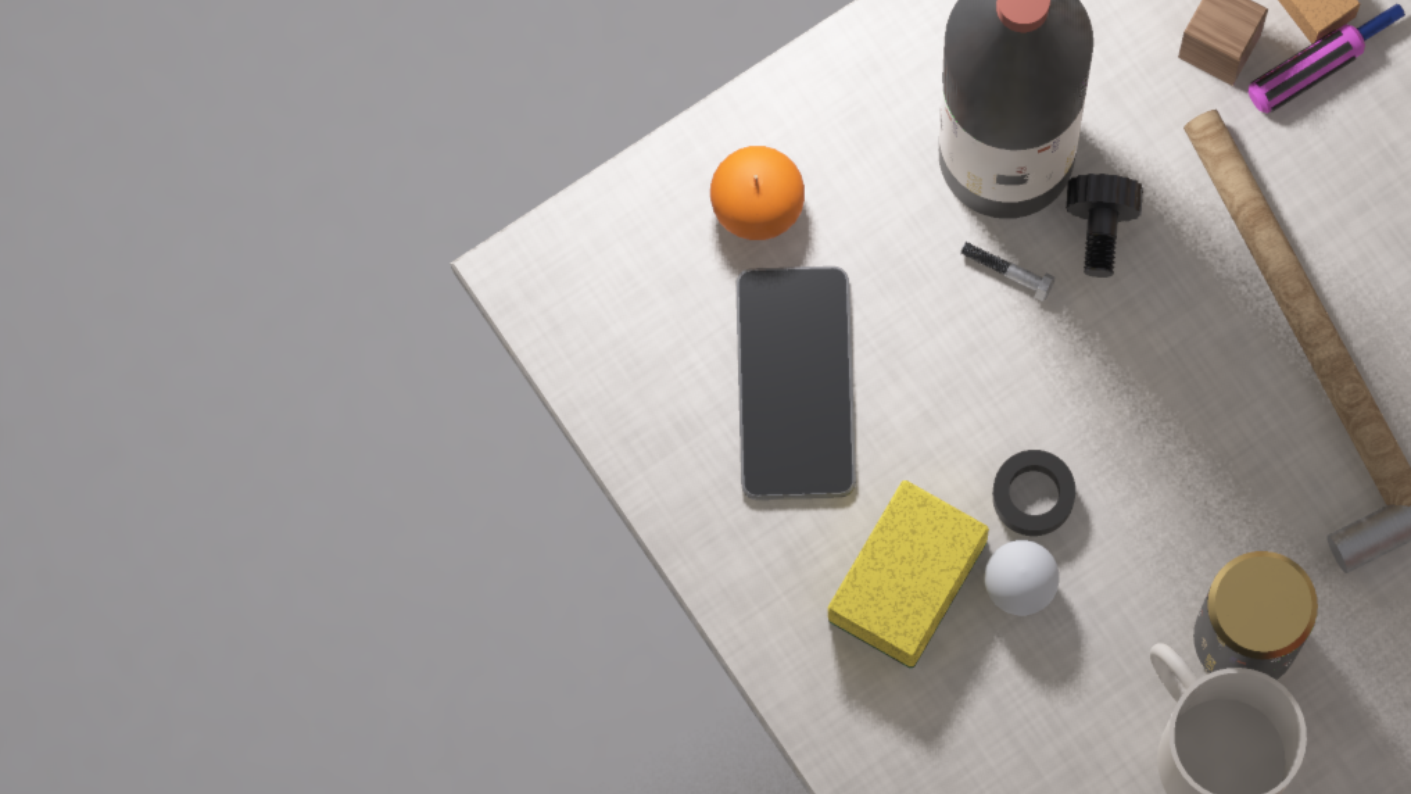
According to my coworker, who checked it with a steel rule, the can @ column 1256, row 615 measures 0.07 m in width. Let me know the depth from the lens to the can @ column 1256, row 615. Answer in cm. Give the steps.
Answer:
True span = 7.0 cm (given)
Edges: (1206, 596), (1305, 639)
Span in pixels = sqrt((1305 - 1206)^2 + (639 - 596)^2) = 108 px
Focal length: about 4190 px
Depth = focal length * true span / span in pixels = 4190 * 7.0 / 108 = 271.6 cm
